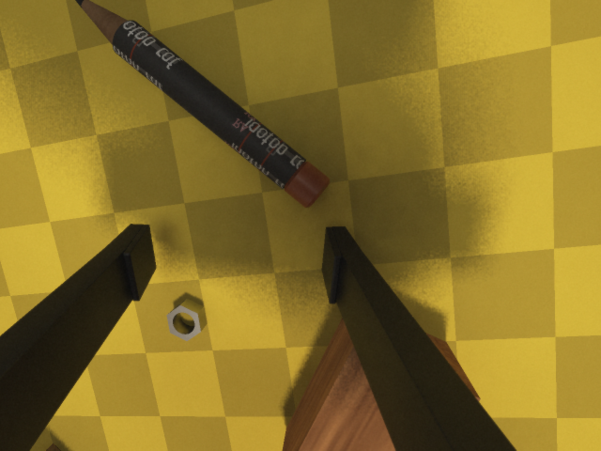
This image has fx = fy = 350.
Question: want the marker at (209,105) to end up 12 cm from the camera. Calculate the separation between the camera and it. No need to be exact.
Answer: approximately 11 cm

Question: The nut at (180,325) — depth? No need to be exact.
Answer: approximately 13 cm

